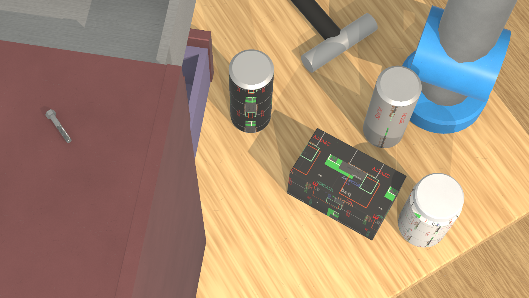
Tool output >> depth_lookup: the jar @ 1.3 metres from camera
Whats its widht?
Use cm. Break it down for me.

Distance from the camera = 130.0 cm (from the question)
Endpoints: (407, 198), (454, 222)
Apparent span = sqrt((454 - 407)**2 + (222 - 198)**2) = 53 px
Focal length ~ 880 px
Physical span = distance from the camera * apparent span / focal length = 130.0 * 53 / 880 = 7.8 cm
